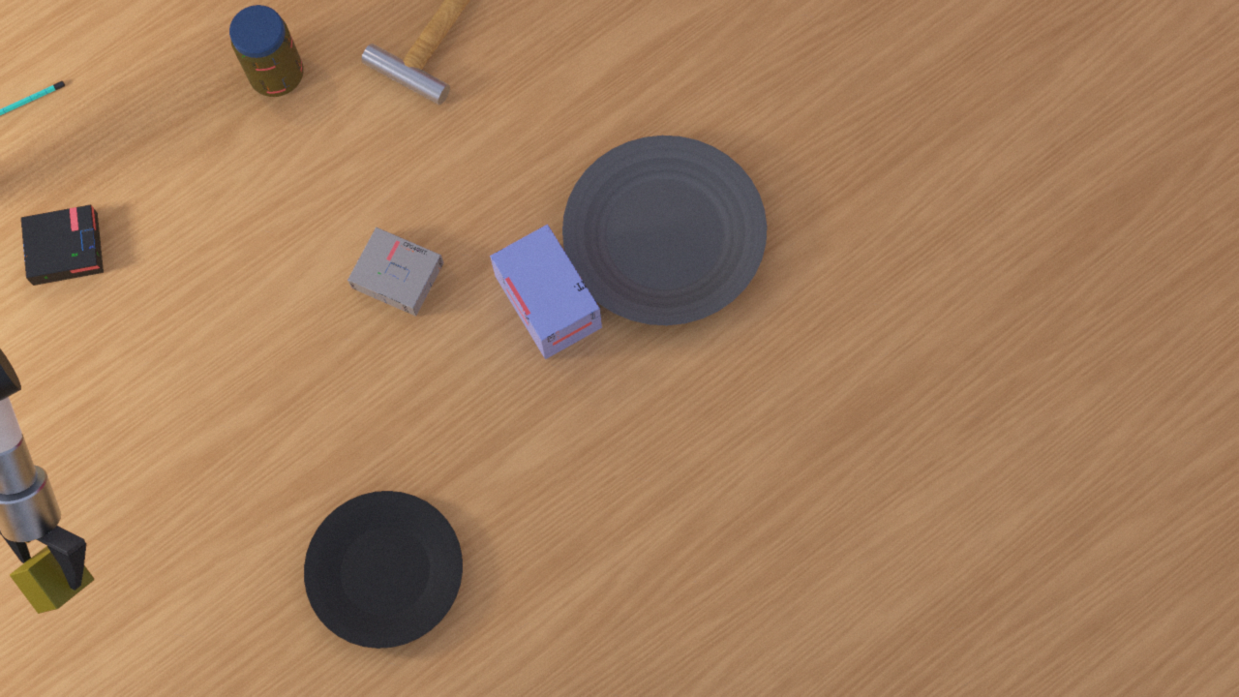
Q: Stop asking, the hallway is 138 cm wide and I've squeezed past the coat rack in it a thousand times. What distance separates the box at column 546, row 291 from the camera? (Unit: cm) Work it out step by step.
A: Real size ~ 7.9 cm
Edge pixels: (516, 309), (577, 273)
Apparent size = sqrt((577 - 516)**2 + (309 - 273)**2) = 71 px
Focal length ~ 1810 px
Distance from the camera = focal length * real size / apparent size = 1810 * 7.9 / 71 = 201.4 cm
